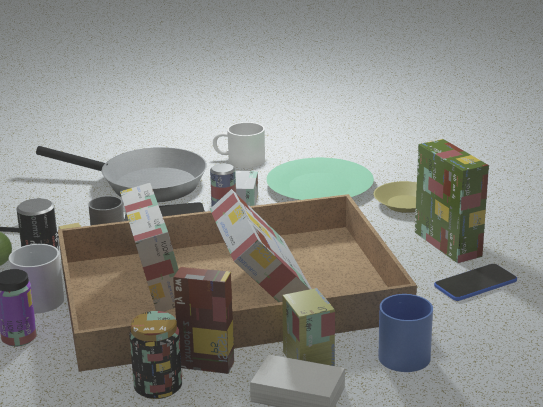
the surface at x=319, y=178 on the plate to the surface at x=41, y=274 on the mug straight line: 2.6 feet.
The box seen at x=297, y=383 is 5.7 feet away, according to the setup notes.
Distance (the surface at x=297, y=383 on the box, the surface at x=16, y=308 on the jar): 1.7 feet.
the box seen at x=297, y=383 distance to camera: 5.7 feet.
